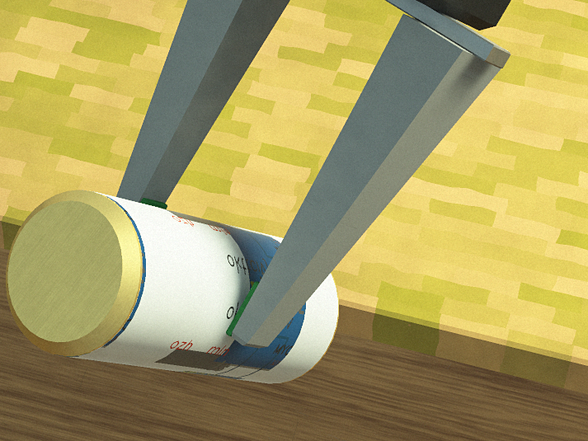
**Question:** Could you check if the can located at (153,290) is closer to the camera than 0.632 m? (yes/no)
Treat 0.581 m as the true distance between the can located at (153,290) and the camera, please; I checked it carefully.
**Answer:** yes

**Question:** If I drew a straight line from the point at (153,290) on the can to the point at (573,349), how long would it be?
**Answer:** about 0.381 m

